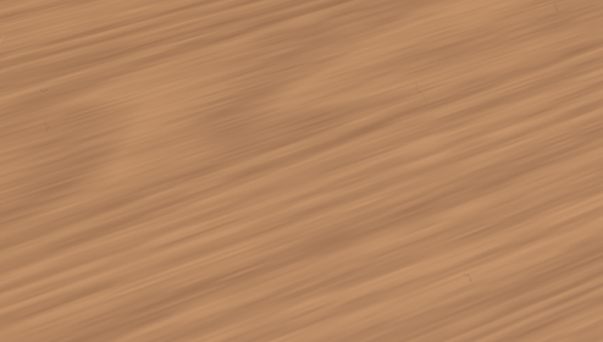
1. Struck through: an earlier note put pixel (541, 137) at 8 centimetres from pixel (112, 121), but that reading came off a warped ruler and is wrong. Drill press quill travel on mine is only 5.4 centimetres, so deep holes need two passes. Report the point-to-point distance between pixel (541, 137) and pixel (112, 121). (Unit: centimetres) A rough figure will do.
9
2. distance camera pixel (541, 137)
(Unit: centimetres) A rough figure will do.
16
